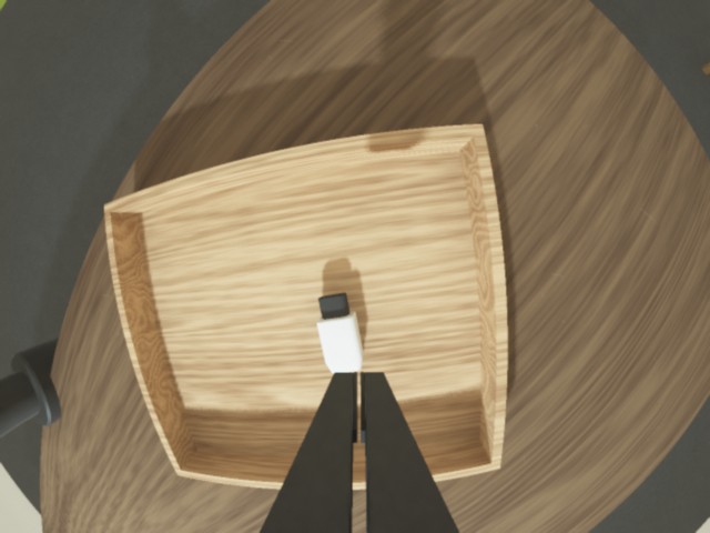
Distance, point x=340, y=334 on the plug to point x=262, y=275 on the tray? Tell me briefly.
About 5.4 cm apart.
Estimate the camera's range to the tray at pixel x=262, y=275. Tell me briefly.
About 16.8 cm.
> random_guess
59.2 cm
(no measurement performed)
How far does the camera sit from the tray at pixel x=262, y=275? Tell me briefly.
About 16.8 cm.
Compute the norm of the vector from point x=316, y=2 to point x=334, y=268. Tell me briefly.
Around 17.3 cm, point to point.
